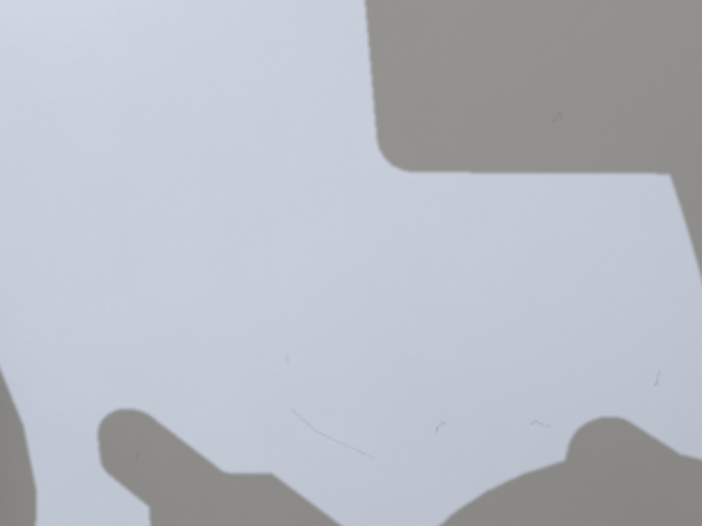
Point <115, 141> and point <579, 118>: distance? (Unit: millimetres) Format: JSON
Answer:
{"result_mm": 78}
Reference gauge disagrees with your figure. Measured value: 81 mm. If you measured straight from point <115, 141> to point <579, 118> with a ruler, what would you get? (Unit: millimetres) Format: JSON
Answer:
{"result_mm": 81}
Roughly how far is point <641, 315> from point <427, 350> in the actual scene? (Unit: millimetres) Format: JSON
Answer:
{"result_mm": 41}
